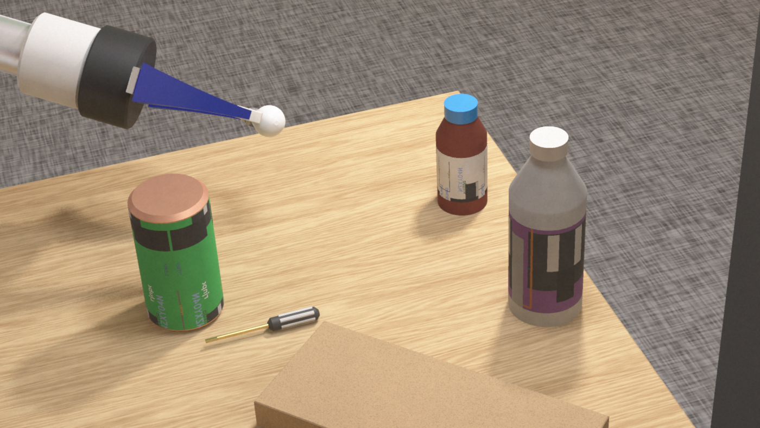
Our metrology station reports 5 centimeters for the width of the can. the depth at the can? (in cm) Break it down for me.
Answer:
Actual span = 5.0 cm (your figure)
Endpoints: (137, 259), (215, 246)
Span in pixels = √((215 − 137)² + (259 − 246)²) = 79 px
Focal length ≈ 1500 px
Depth = focal length × actual span ÷ span in pixels = 1500 × 5.0 ÷ 79 = 94.9 cm
